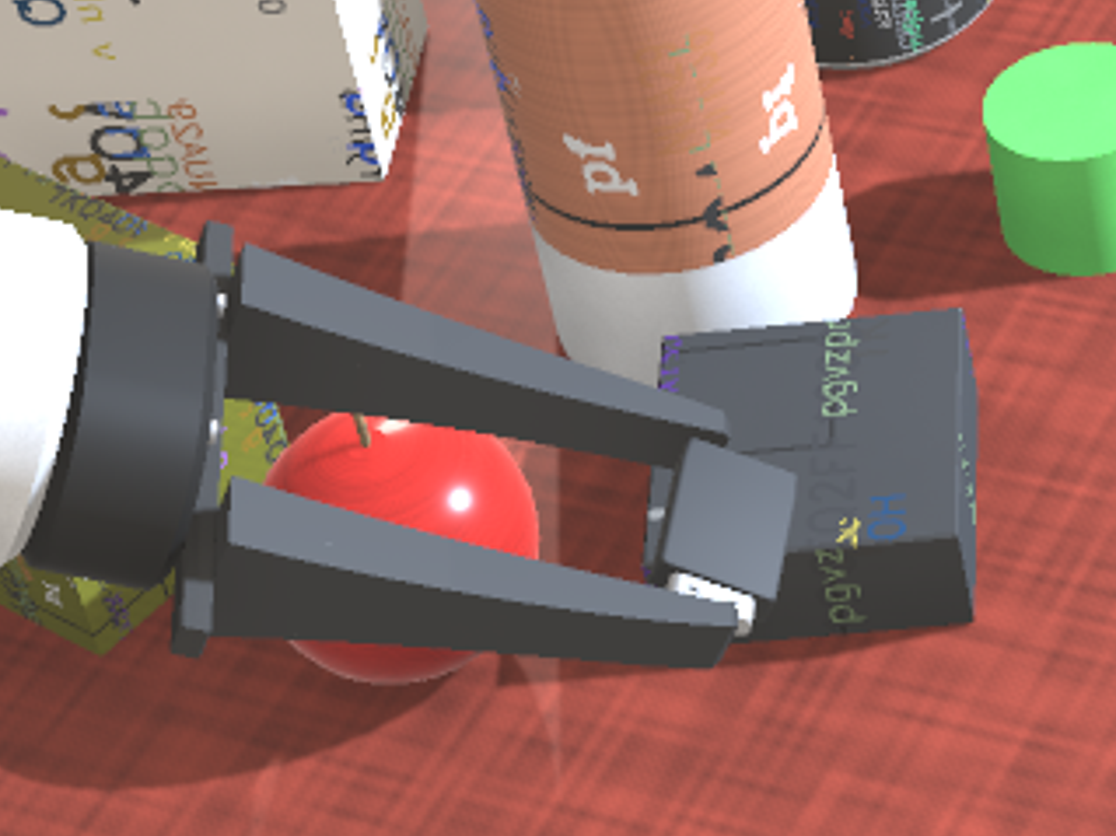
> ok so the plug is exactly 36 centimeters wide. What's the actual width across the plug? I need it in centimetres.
That 36 centimeters doesn't fit this picture. I'd estimate 2.5 centimeters.
